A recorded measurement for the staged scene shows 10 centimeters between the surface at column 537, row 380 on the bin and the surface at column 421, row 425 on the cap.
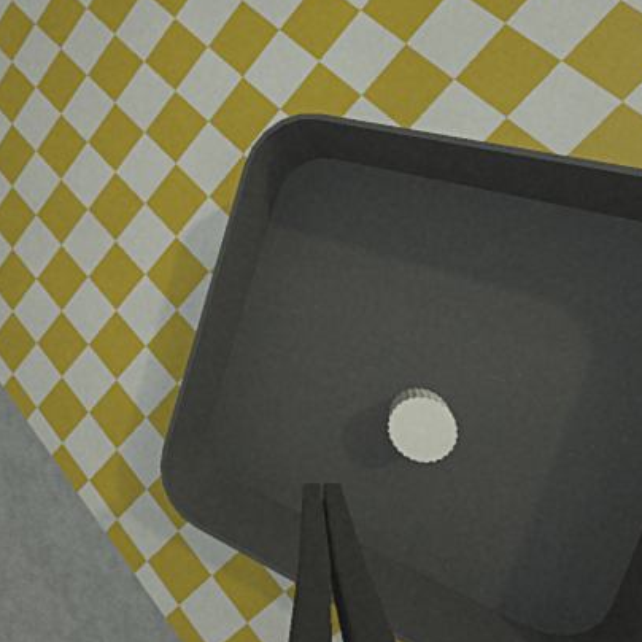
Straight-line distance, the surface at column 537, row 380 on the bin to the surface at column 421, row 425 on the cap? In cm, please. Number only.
10

